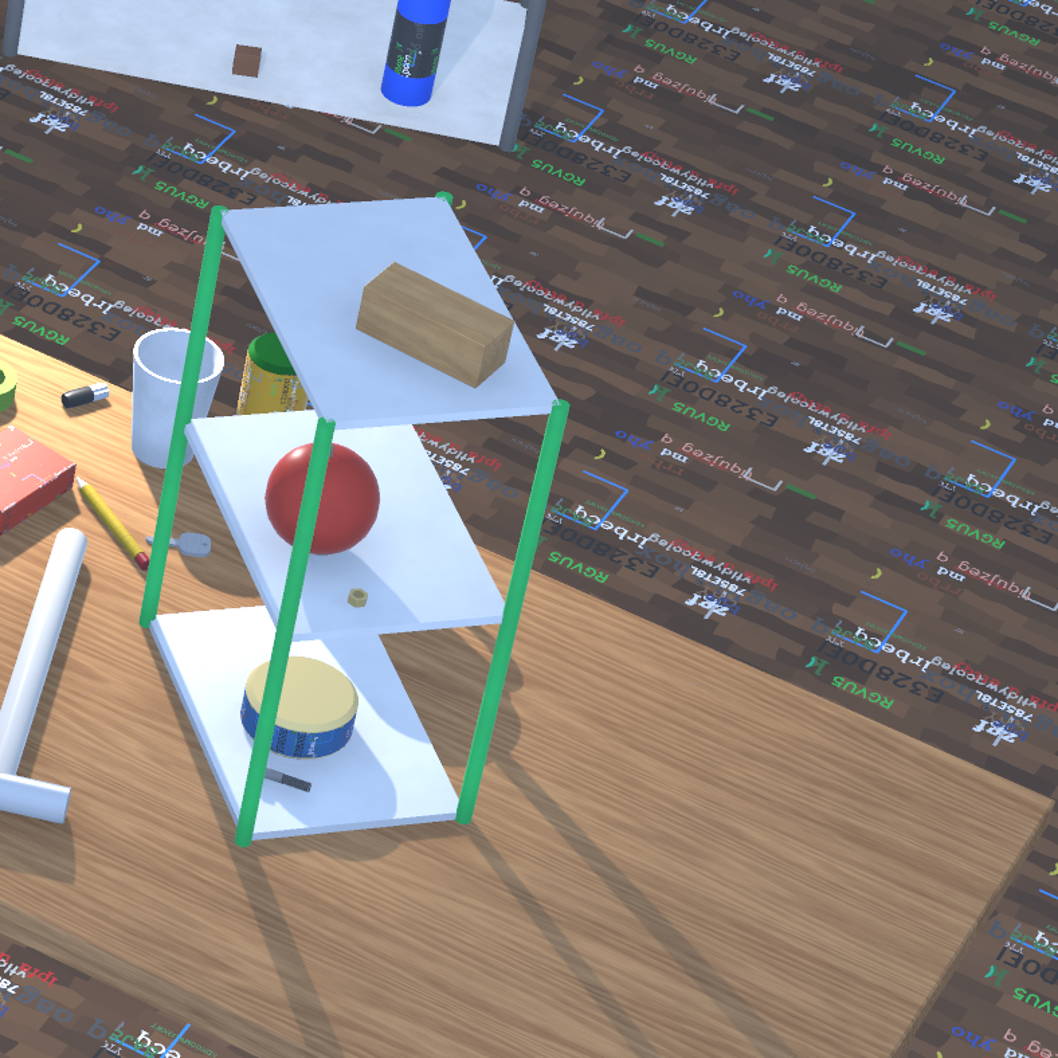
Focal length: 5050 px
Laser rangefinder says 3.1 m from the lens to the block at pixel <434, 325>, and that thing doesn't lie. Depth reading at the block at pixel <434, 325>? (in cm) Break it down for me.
Depth ~ 310.0 cm (as stated)
No estimate is needed, so the answer is 310.0 cm.
